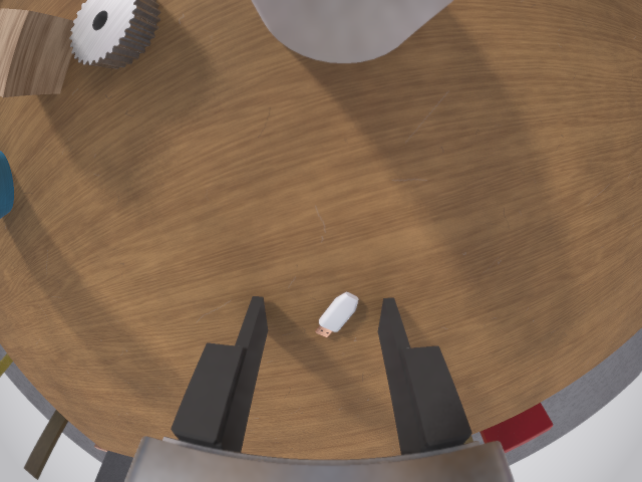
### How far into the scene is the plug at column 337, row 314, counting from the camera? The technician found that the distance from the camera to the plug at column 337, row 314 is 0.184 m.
0.184 m

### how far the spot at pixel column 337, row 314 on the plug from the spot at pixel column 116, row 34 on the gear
0.223 m

